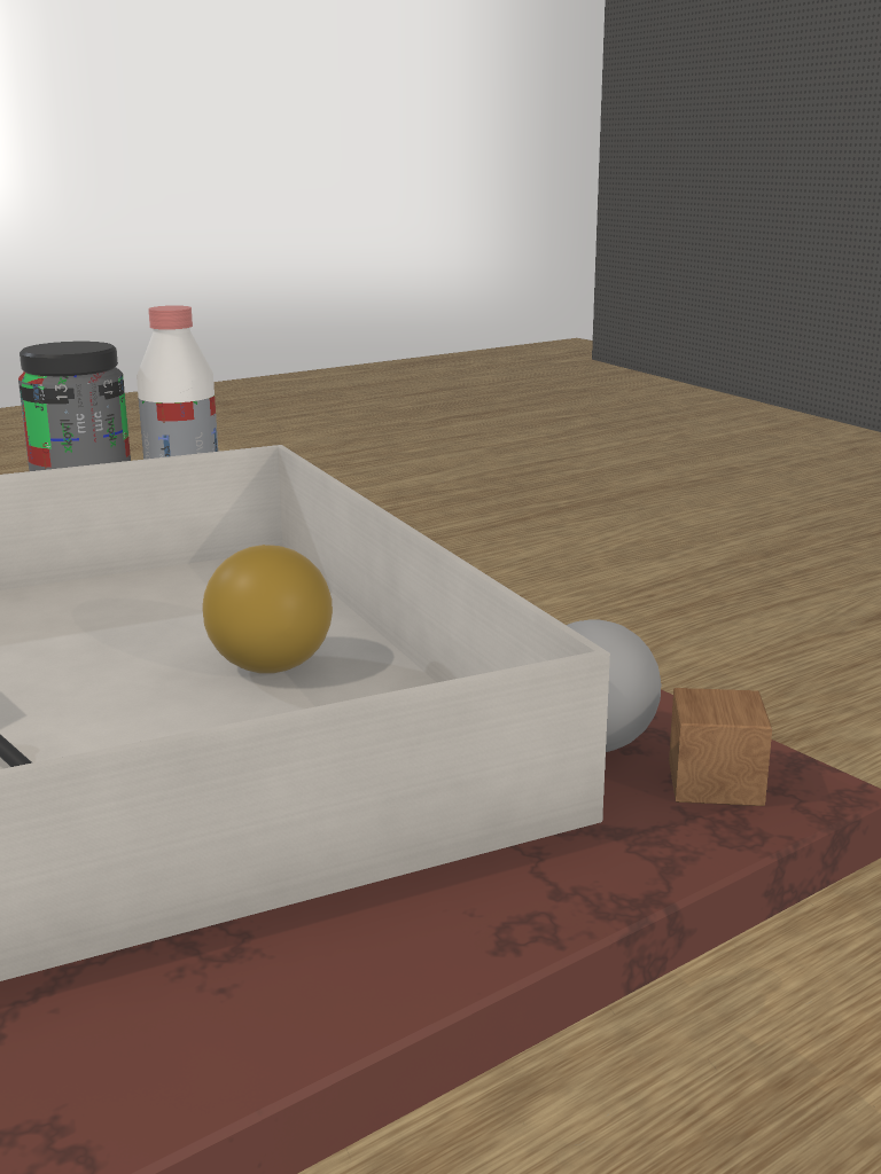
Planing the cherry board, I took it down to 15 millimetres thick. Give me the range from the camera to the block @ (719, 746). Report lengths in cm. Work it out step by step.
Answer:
Real size ≈ 4.1 cm
Edge pixels: (671, 744), (770, 748)
Size in the image = sqrt((770 - 671)^2 + (748 - 744)^2) = 99 px
Focal length ≈ 1230 px
Depth = focal length * real size / size in the image = 1230 * 4.1 / 99 = 50.9 cm
